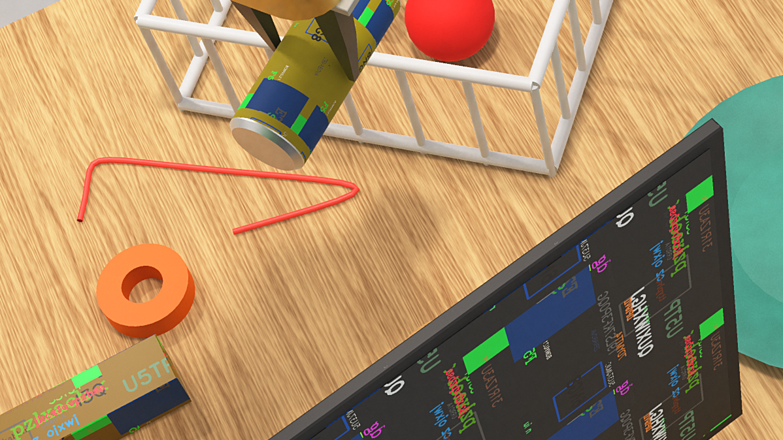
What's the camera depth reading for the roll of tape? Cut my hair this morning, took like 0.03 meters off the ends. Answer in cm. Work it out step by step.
Real size ≈ 7.0 cm
Edge pixels: (105, 315), (186, 266)
Apparent size = sqrt((186 - 105)^2 + (315 - 266)^2) = 95 px
Focal length ≈ 1940 px
Depth = focal length * real size / apparent size = 1940 * 7.0 / 95 = 142.9 cm
